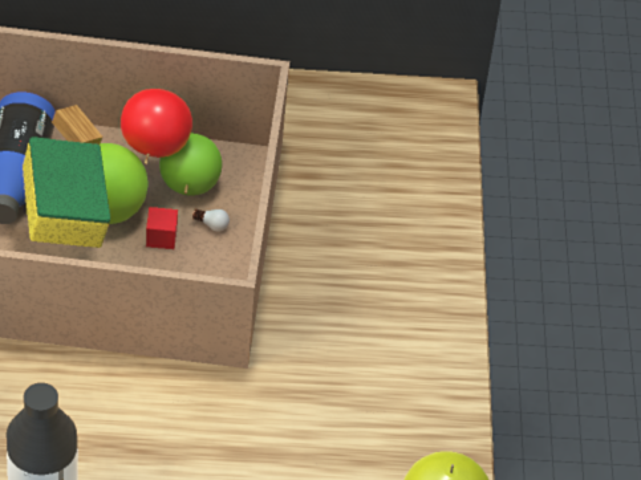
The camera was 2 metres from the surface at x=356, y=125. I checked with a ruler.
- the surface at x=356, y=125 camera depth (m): 2
